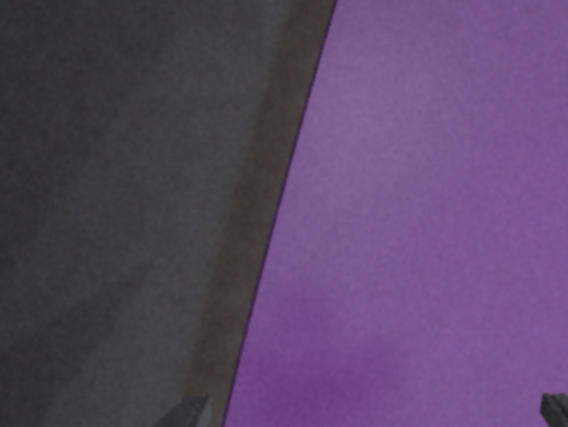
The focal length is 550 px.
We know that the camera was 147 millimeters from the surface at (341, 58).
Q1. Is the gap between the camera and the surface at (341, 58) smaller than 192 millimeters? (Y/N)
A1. Y

